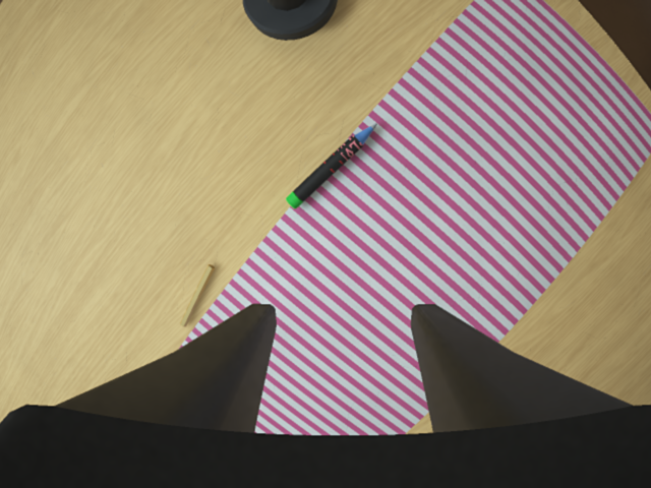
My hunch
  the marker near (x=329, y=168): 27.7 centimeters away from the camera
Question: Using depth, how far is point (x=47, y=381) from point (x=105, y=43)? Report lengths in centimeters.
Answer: Estimated: 42.8 centimeters.

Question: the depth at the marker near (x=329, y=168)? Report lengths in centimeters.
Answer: I'd say 37.1 centimeters.

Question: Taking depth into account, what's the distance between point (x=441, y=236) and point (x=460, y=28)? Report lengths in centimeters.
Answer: approx 20.1 centimeters

